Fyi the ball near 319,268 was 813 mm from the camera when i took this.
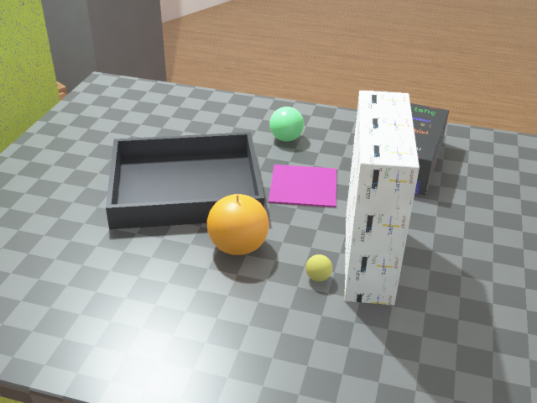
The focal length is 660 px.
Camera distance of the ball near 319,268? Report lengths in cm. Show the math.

Distance from the camera ≈ 81.3 cm, as given
There's nothing to calculate: the depth is 81.3 cm.
